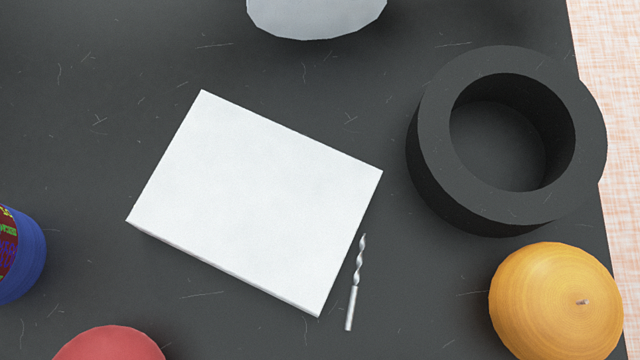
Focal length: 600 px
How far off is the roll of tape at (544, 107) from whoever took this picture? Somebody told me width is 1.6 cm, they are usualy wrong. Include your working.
Actual span ≈ 12.2 cm
Opposite edges: (413, 184), (591, 95)
Span in the image = √((591 - 413)² + (184 - 95)²) = 199 px
Distance from the camera = focal length × actual span / span in the image = 600 × 12.2 / 199 = 36.8 cm
